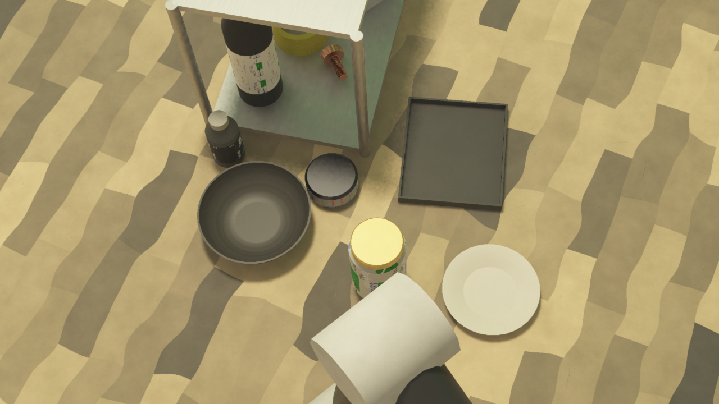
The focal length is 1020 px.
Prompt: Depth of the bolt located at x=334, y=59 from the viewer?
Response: approx. 172 cm

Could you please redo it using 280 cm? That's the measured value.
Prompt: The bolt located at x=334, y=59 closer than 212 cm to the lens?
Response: no

